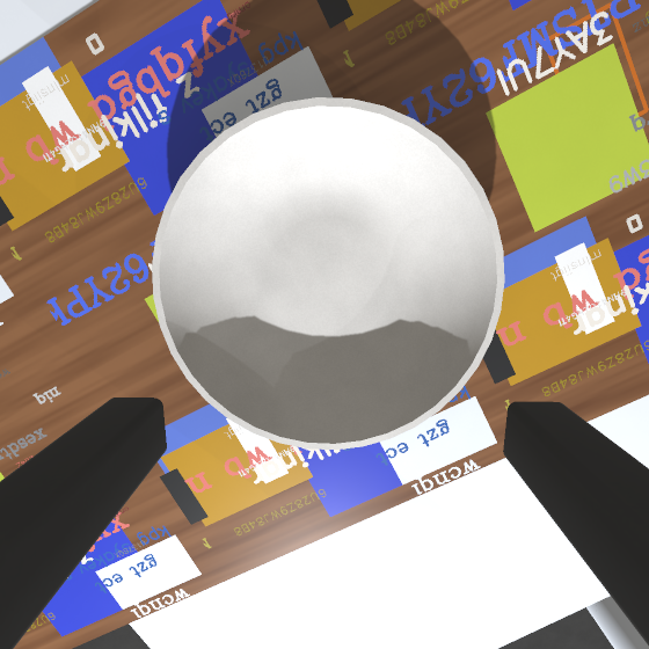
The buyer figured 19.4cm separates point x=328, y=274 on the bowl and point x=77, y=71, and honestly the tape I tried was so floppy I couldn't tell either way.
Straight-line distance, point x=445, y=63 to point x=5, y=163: 20.4cm.
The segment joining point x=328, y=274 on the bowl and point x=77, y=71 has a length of 14.2cm.
